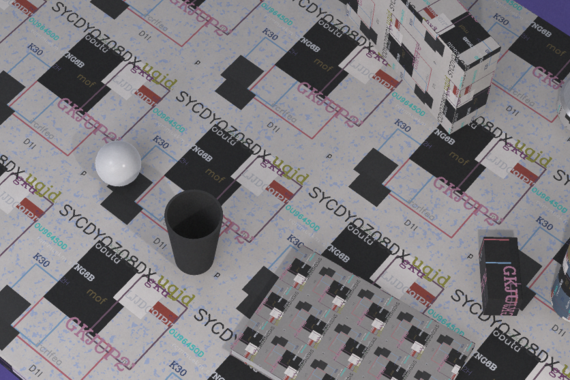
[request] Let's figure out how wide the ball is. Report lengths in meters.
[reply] 0.05
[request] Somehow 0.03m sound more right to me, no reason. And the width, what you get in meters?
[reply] 0.05
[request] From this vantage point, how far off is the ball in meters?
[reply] 2.01
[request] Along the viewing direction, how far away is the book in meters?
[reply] 1.93
